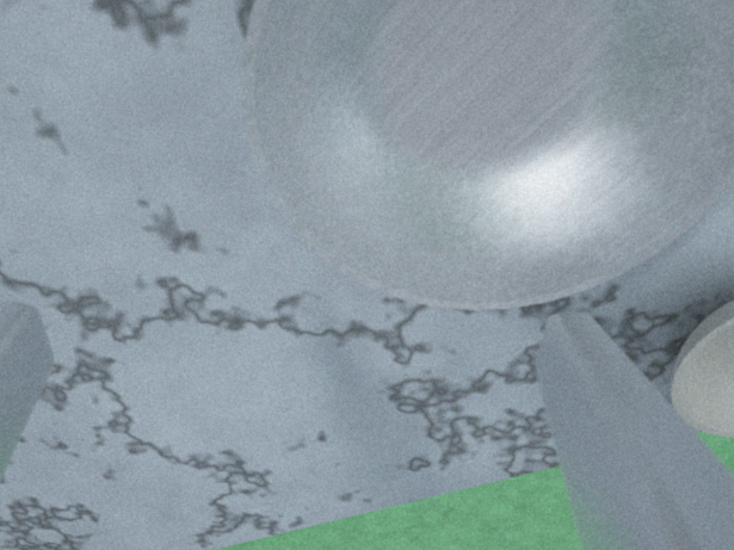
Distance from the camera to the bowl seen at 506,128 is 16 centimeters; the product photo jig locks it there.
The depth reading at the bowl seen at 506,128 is 16 centimeters.
